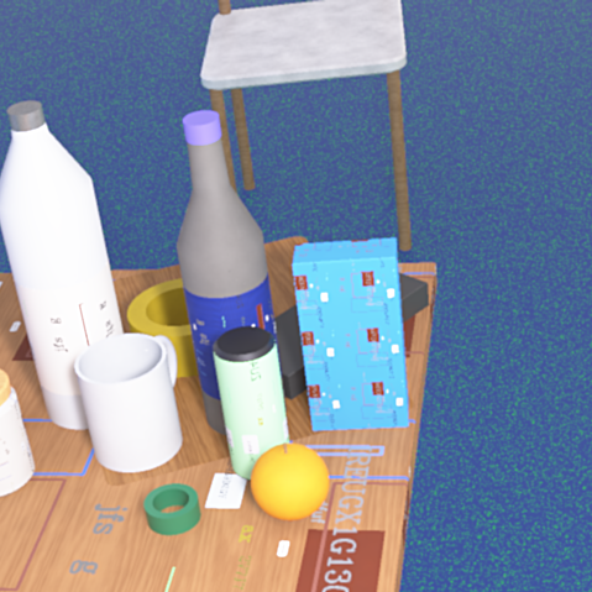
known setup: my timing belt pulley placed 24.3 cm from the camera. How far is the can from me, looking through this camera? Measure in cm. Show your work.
Actual size ≈ 5.2 cm
Opposite edges: (222, 407), (282, 397)
Size in the image = √((282 - 222)² + (407 - 397)²) = 61 px
Focal length ≈ 1400 px
Distance from the camera = focal length · actual size / size in the image = 1400 · 5.2 / 61 = 119.3 cm
